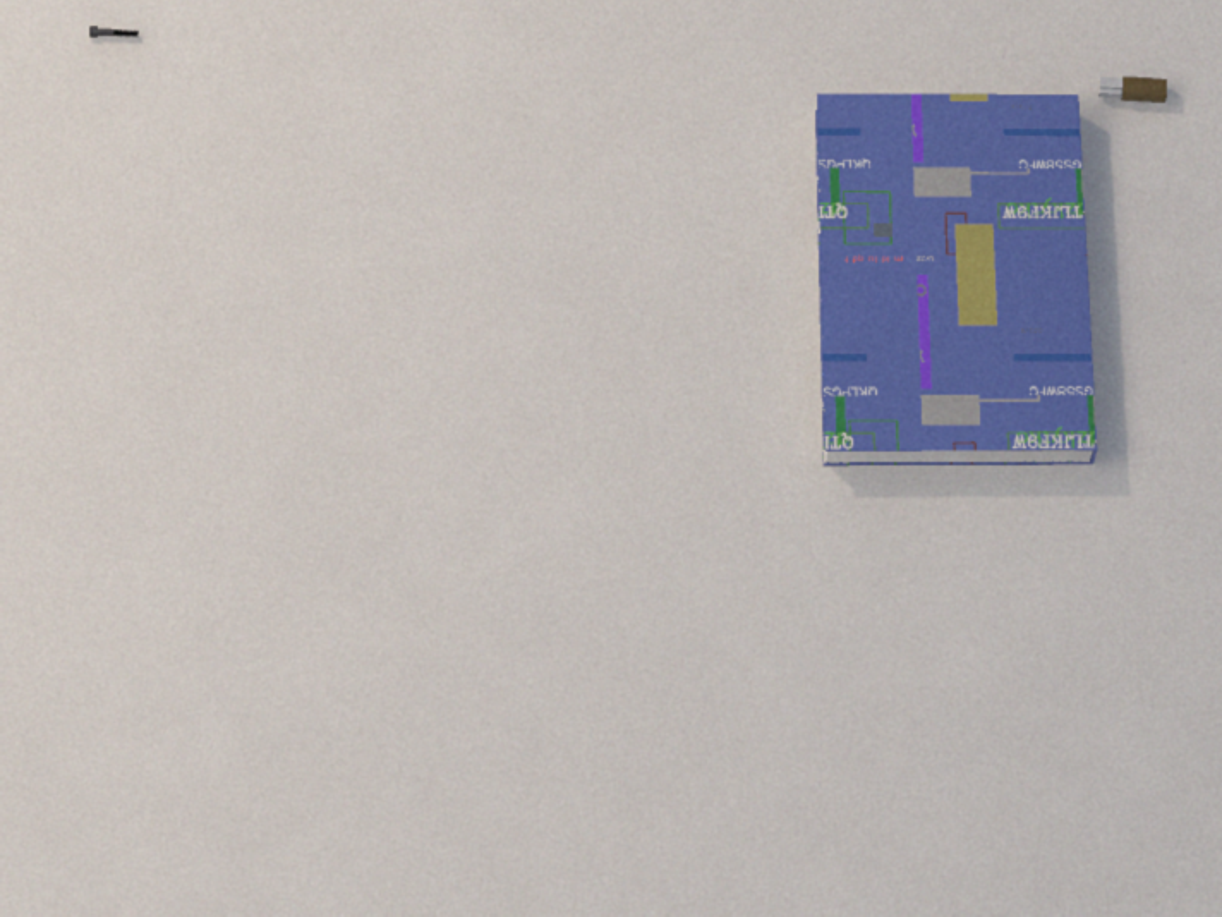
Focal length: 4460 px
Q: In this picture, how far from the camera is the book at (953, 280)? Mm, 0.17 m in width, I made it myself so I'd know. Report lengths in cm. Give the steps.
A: True size ≈ 17.0 cm, as given
Edges: (818, 282), (1086, 276)
Size in the image = sqrt((1086 - 818)^2 + (282 - 276)^2) = 268 px
Depth = focal length * true size / size in the image = 4460 * 17.0 / 268 = 282.9 cm
